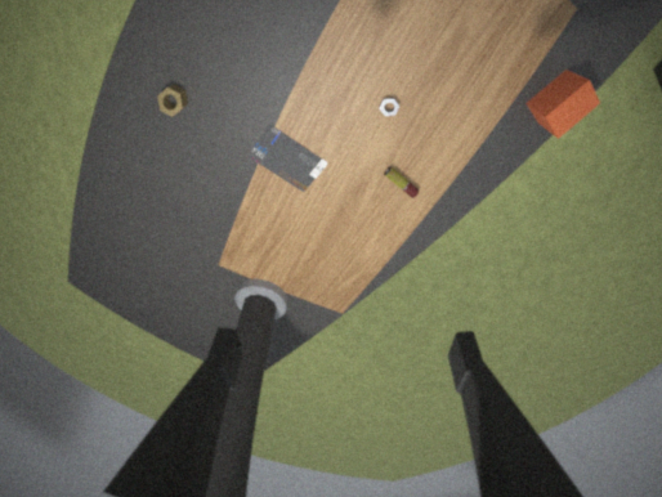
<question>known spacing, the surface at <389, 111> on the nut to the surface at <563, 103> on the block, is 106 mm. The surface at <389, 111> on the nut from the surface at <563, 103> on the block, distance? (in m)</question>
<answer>The stated value is 0.106 m.</answer>
